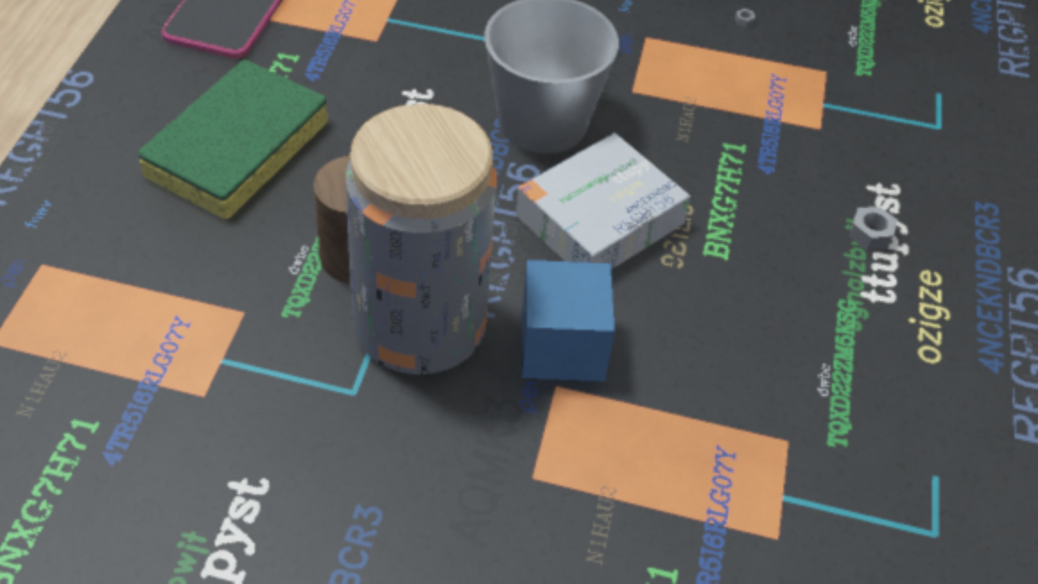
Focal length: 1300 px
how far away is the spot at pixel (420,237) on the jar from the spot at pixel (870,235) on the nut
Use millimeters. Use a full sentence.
The segment joining the spot at pixel (870,235) on the nut and the spot at pixel (420,237) on the jar has a length of 329 mm.
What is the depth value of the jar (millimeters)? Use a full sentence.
Relative to the camera, the jar sits at a depth of 676 mm.
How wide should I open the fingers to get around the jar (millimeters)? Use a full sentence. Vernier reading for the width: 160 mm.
In reality, the jar is 160 mm wide.
